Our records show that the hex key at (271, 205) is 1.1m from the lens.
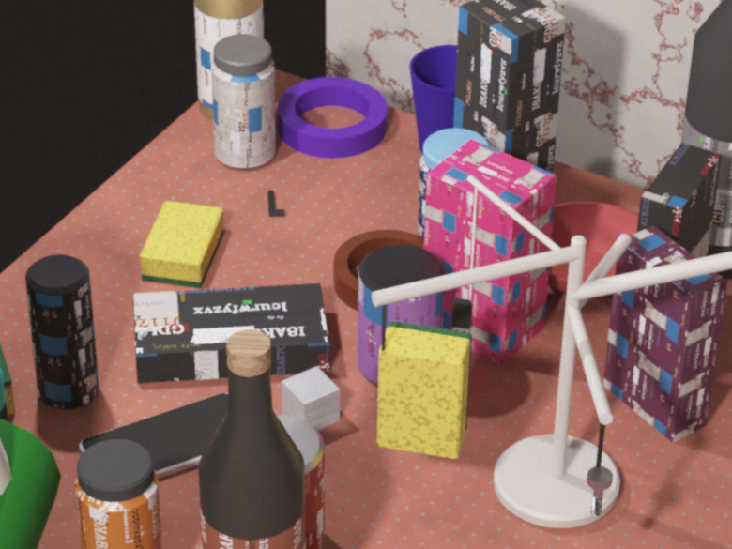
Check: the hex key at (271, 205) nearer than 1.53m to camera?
Yes.
